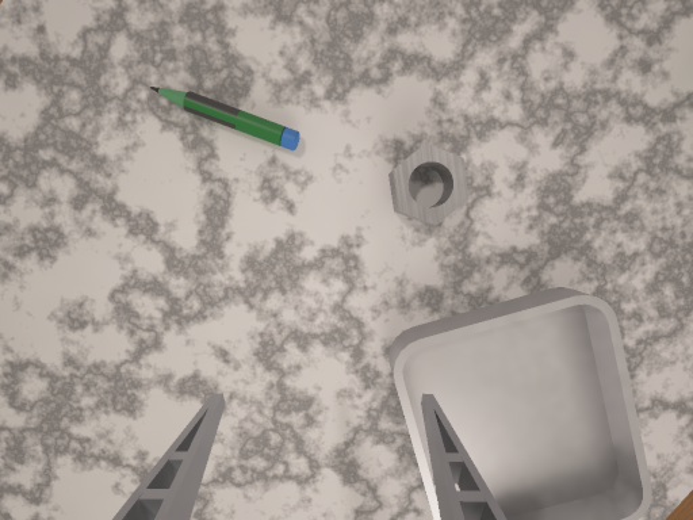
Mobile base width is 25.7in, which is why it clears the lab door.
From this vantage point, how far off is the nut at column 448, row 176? Roughly 7.8in.
